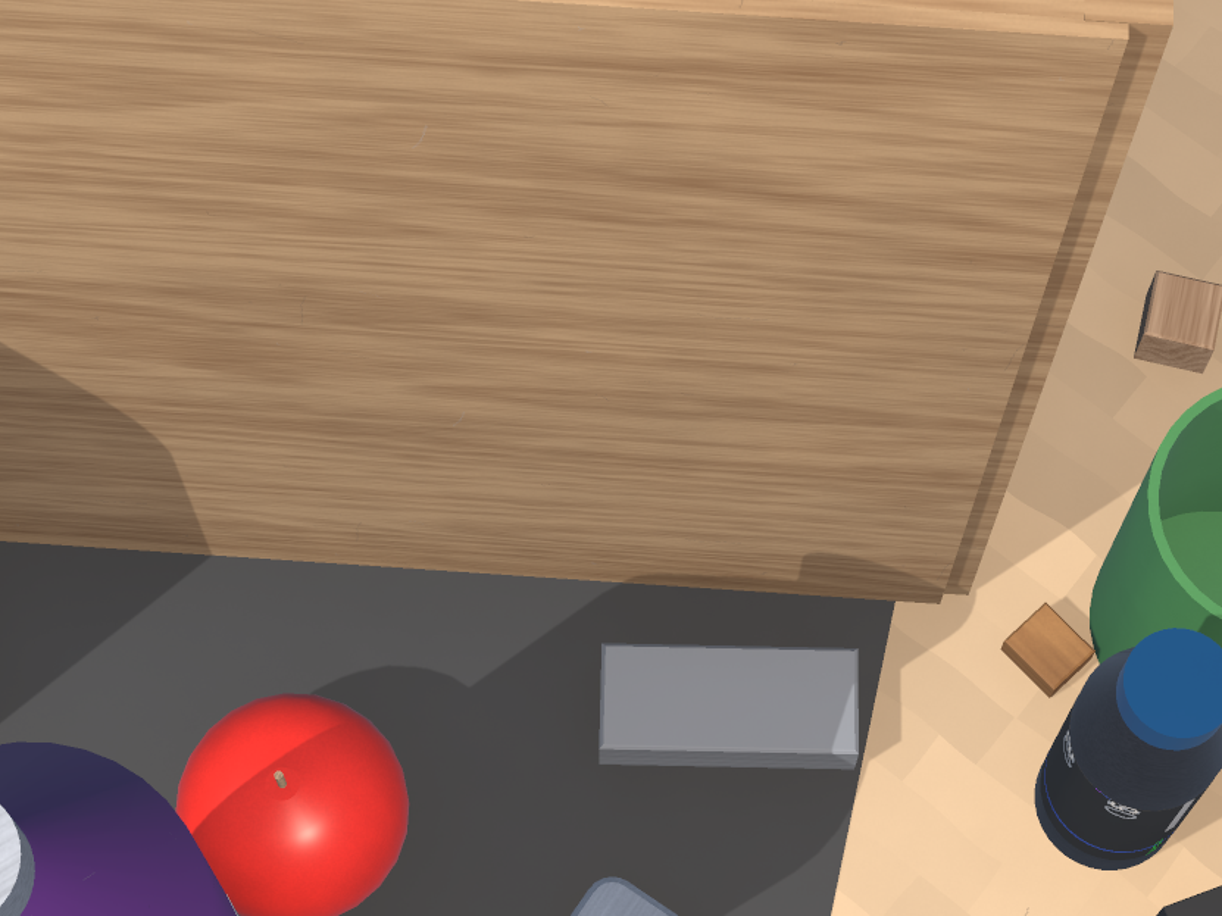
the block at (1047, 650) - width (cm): 2.1
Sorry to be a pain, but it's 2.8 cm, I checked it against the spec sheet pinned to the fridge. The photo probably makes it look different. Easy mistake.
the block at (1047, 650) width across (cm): 2.8
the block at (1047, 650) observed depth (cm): 124.9
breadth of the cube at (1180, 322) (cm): 3.1
